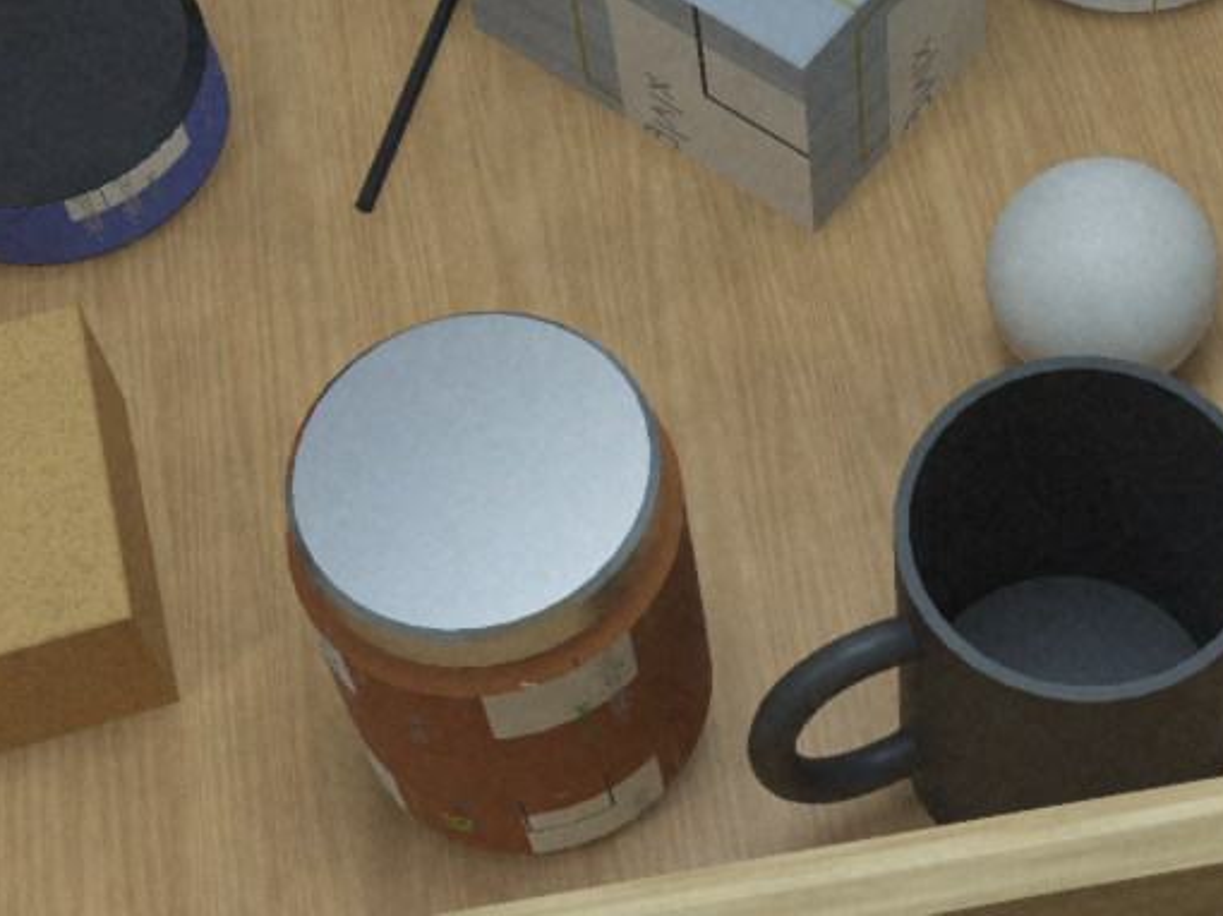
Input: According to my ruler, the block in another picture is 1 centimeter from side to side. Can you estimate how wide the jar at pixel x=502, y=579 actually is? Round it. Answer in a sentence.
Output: I'd put it at 8 centimeters.
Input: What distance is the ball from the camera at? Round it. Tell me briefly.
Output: 64 centimeters, roughly.
